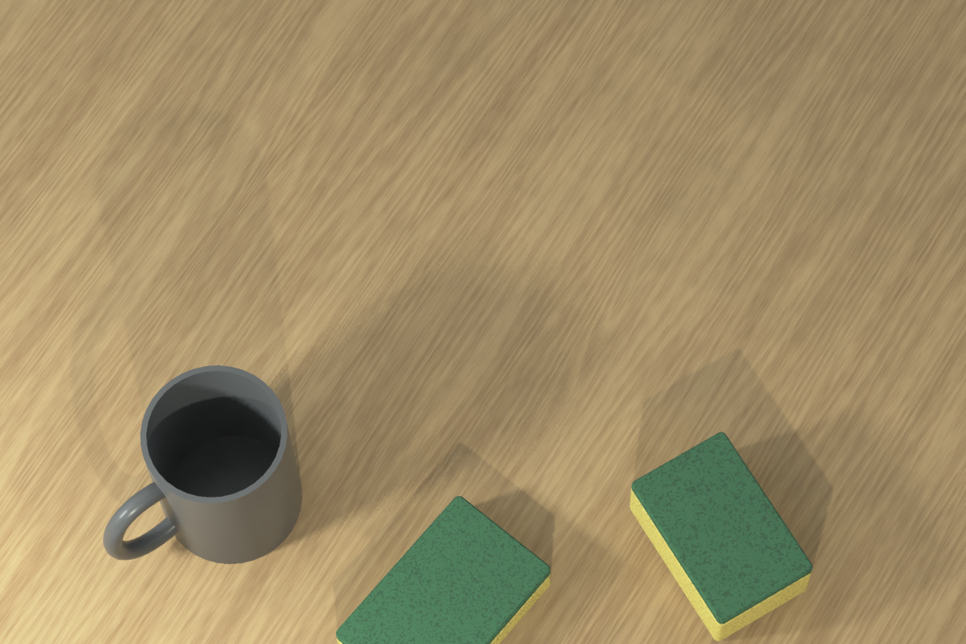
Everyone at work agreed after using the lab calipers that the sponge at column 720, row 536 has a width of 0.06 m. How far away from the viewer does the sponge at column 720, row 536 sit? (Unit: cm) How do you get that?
Real span = 6.0 cm, as given
Edge pixels: (668, 568), (771, 502)
Apparent span = sqrt((771 - 668)**2 + (568 - 502)**2) = 122 px
Focal length ~ 2910 px
Distance from the camera = focal length * real span / apparent span = 2910 * 6.0 / 122 = 143.1 cm
